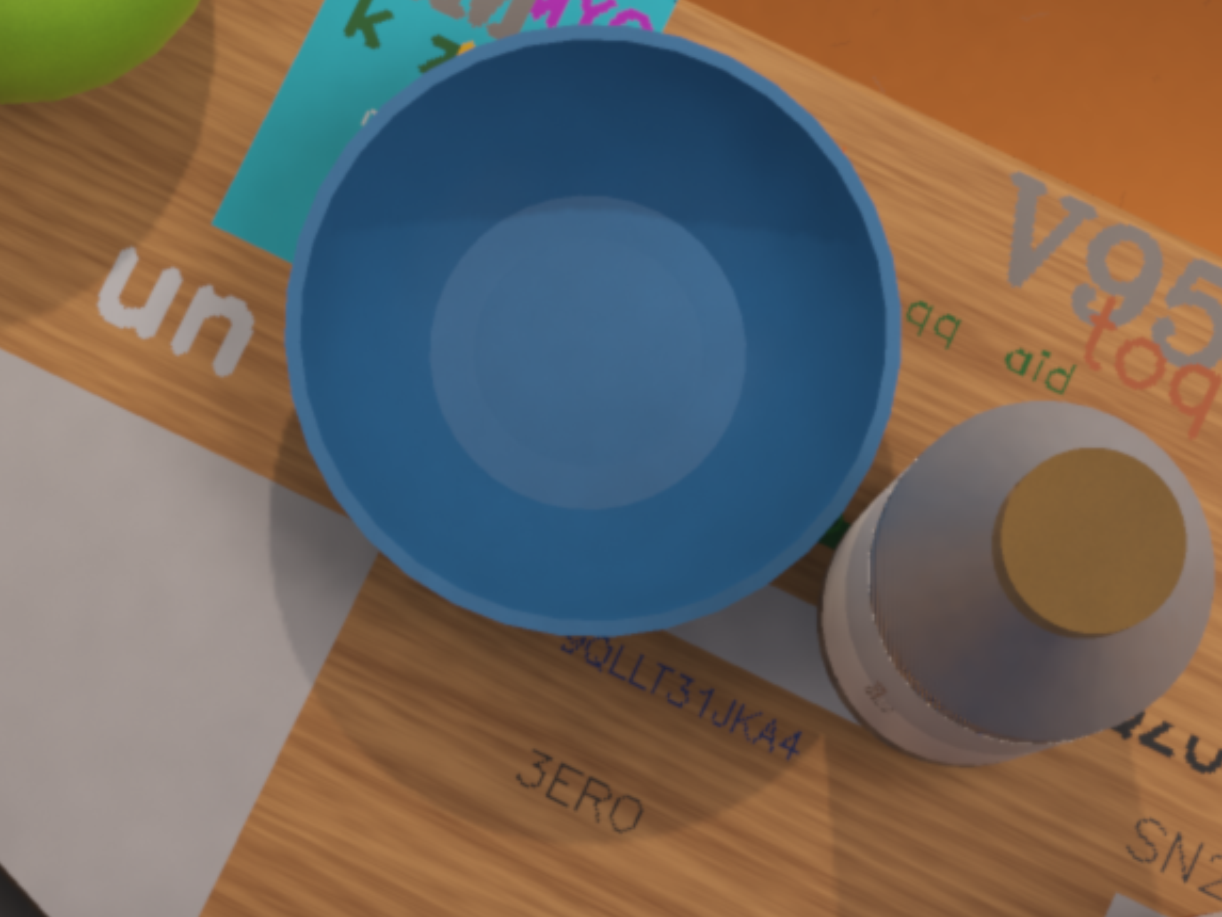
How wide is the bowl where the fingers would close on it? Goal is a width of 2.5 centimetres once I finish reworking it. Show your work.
Distance from the camera ≈ 85.5 cm
Edges: (303, 426), (884, 233)
Size in the image = √((884 - 303)² + (426 - 233)²) = 612 px
Focal length ≈ 4390 px
Physical size = distance from the camera · size in the image / focal length = 85.5 · 612 / 4390 = 11.9 cm
